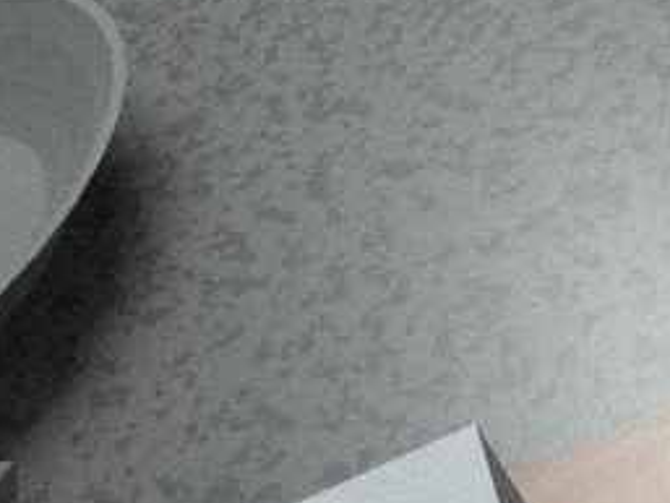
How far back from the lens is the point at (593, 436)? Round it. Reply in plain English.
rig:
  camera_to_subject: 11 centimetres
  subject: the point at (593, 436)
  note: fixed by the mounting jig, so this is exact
The range from the camera to the point at (593, 436) is 11 centimetres.
